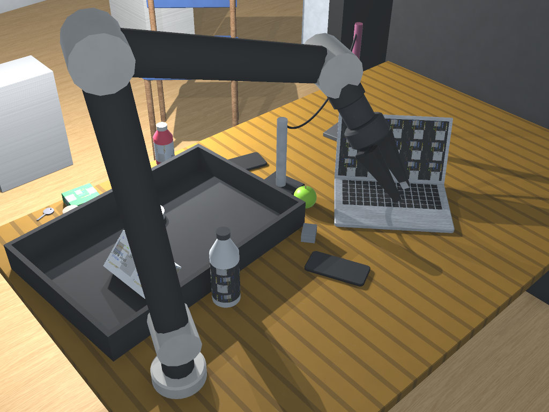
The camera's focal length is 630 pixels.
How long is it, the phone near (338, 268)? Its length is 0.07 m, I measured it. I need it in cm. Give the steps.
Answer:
True size = 7.0 cm (as stated)
So the length is 7.0 cm.
